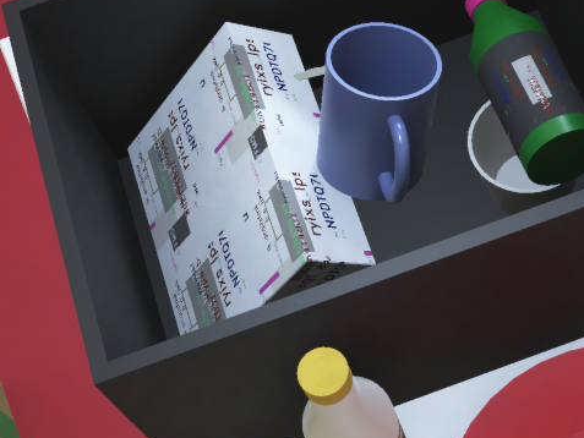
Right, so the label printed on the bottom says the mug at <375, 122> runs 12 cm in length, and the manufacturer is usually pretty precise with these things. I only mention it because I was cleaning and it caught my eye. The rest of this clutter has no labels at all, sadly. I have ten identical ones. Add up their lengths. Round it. 120 cm.
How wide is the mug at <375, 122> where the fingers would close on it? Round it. About 7 cm.
